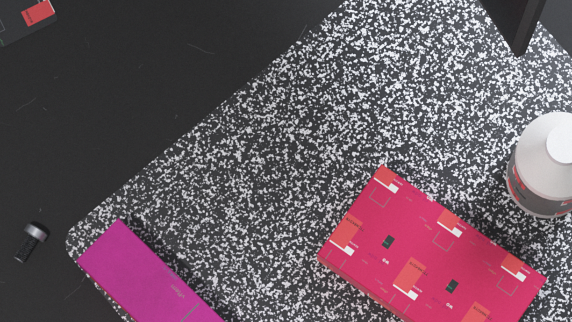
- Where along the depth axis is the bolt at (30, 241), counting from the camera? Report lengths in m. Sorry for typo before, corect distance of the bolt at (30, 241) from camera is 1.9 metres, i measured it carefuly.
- 1.9 metres
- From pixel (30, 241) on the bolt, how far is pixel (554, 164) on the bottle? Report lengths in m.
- 0.4 metres
